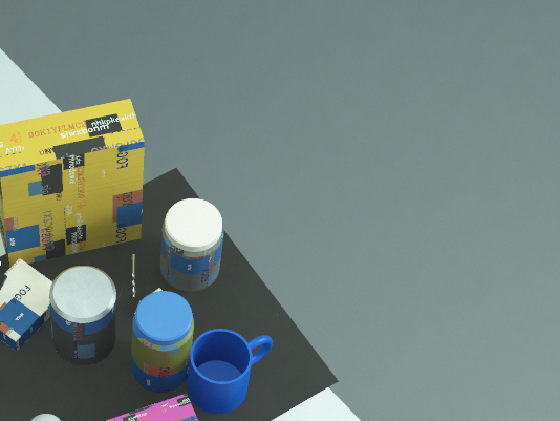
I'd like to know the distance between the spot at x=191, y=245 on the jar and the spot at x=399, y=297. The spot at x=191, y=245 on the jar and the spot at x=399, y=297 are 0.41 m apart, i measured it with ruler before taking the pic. 0.41 m
